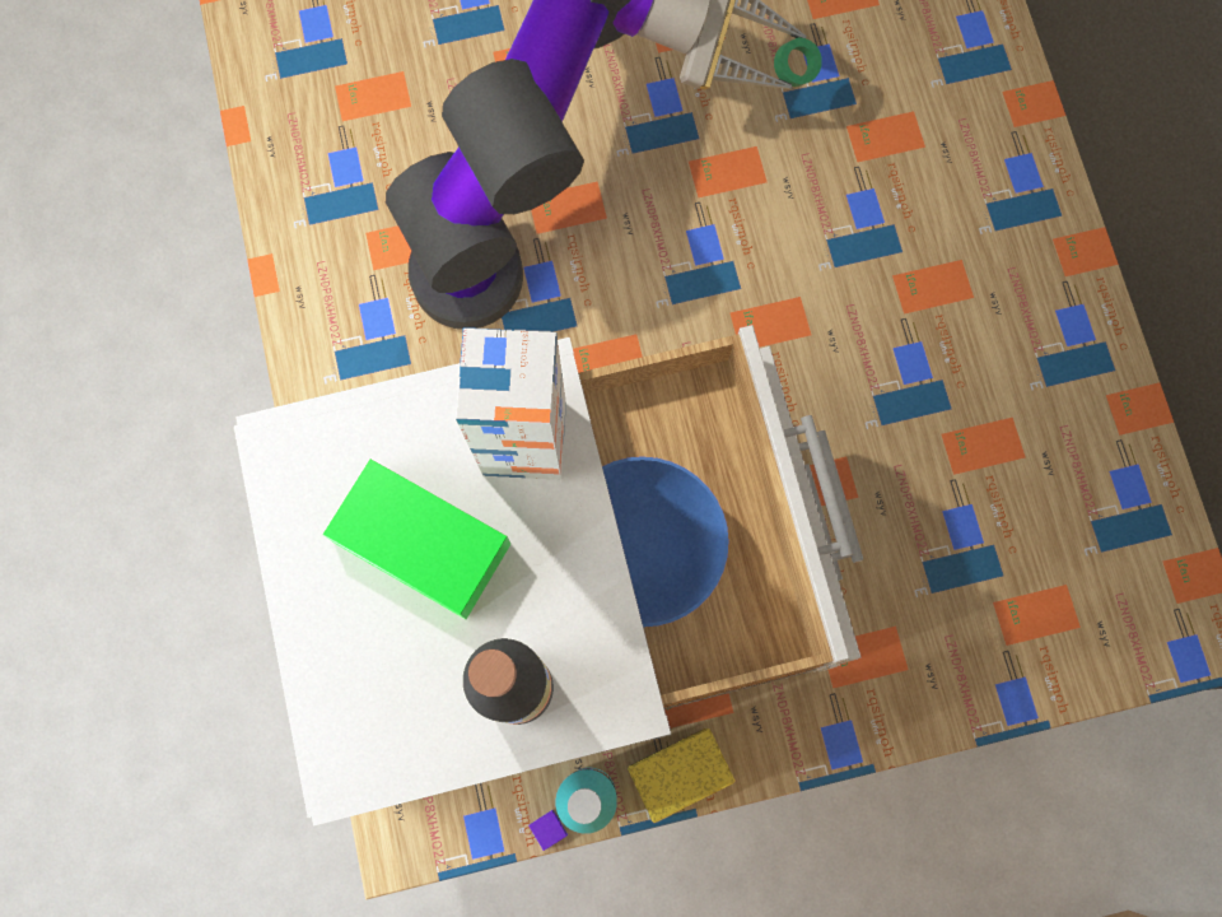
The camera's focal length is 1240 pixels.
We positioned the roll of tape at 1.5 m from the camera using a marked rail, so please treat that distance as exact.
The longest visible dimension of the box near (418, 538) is 0.15 m.
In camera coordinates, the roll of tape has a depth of 1.5 m.
